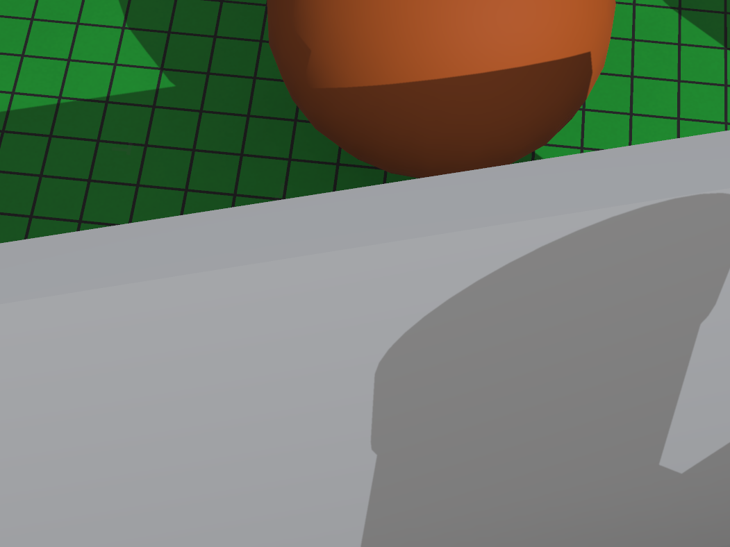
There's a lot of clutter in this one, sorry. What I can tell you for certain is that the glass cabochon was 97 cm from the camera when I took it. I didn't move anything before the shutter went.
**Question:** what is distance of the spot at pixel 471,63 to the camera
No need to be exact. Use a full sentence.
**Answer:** Measured from the camera, the spot at pixel 471,63 is 29 cm away.

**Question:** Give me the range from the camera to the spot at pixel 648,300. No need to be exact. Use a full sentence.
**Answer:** Measured from the camera, the spot at pixel 648,300 is 21 cm away.

